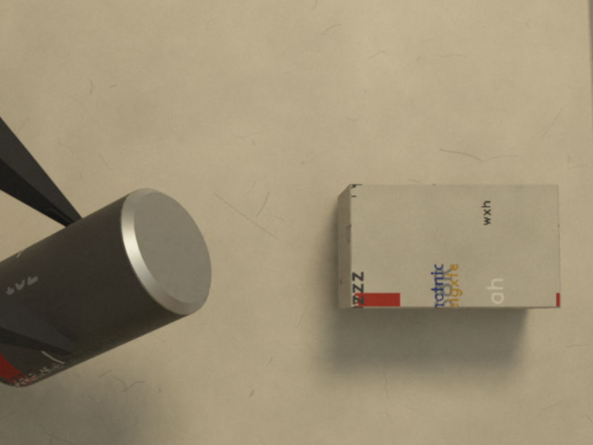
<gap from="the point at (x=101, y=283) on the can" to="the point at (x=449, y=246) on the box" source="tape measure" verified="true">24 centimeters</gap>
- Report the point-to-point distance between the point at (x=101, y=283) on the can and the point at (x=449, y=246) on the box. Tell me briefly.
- I'll go with the given 24 centimeters.
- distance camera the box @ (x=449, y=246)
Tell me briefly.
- It's 74.4 centimeters away.
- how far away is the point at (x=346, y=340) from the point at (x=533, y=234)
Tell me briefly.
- Straight line: 15 centimeters.
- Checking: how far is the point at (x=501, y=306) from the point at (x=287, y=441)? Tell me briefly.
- I get 17.5 centimeters.
